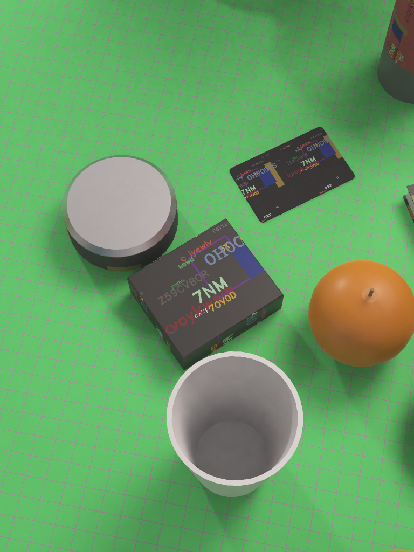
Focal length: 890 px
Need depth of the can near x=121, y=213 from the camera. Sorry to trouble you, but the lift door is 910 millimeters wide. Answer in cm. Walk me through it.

Physical span ≈ 8.3 cm
Edges: (65, 224), (176, 202)
Span in pixels = √((176 − 65)² + (224 − 202)²) = 113 px
Depth = focal length × physical span ÷ span in pixels = 890 × 8.3 ÷ 113 = 65.4 cm
